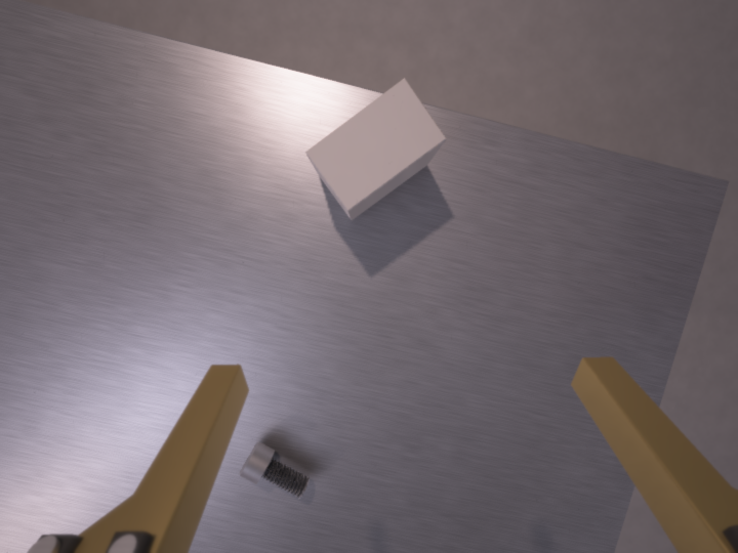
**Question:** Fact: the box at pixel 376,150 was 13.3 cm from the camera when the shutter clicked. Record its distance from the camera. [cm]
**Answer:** 13.3

